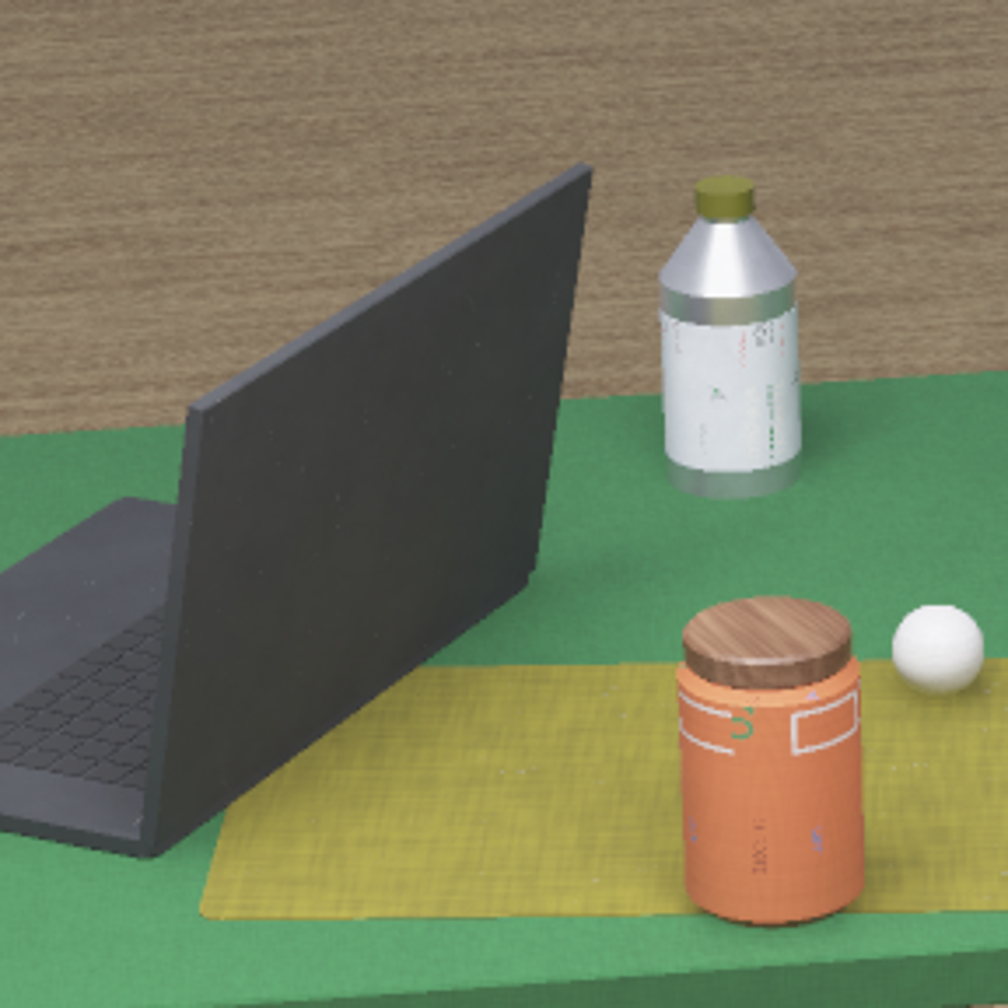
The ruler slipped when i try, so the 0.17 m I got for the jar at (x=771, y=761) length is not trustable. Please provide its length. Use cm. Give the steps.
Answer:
Depth ≈ 250.8 cm
Edges: (766, 600), (775, 925)
Size in the image = √((775 − 766)² + (925 − 600)²) = 325 px
Focal length ≈ 5890 px
Real size = depth × size in the image / focal length = 250.8 × 325 / 5890 = 13.8 cm
